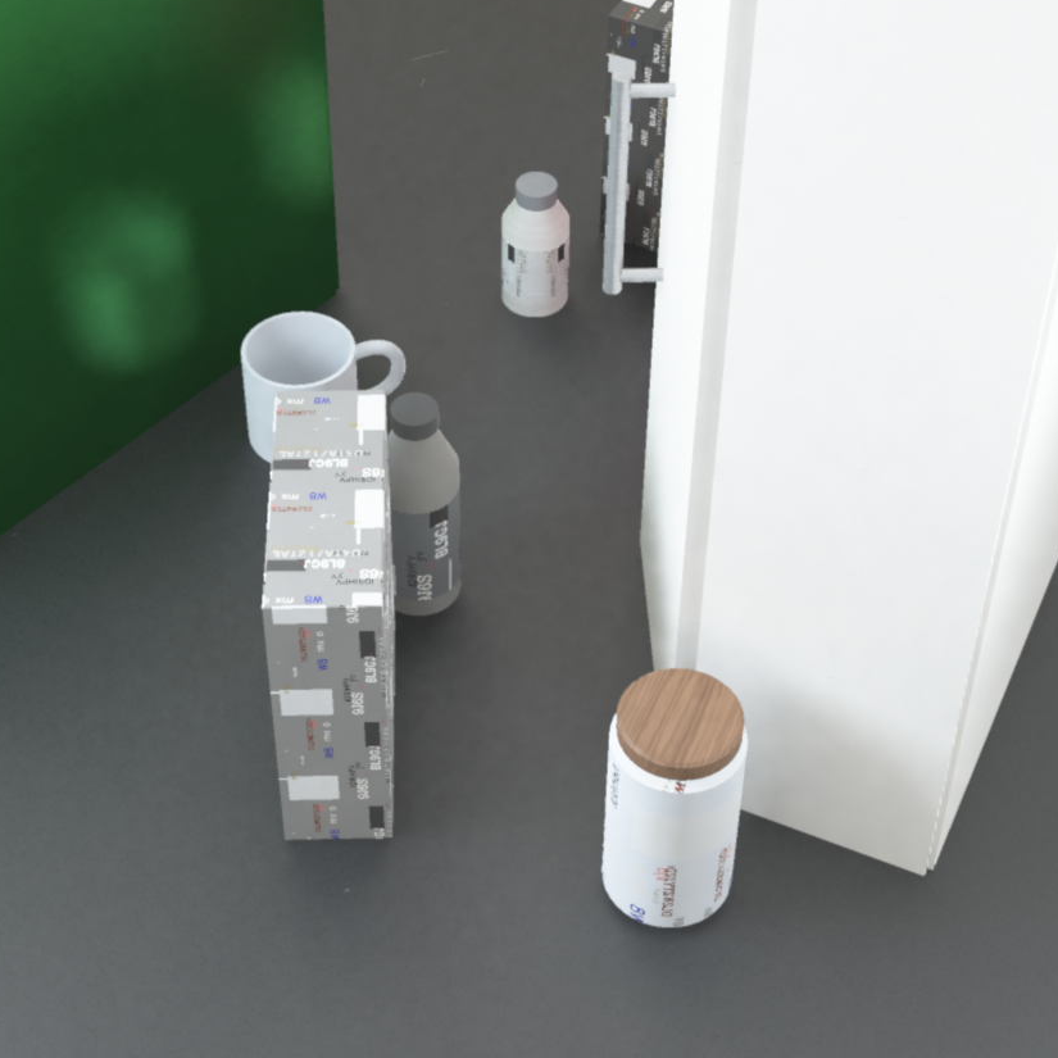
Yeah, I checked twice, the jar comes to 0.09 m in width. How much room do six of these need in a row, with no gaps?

0.54 m

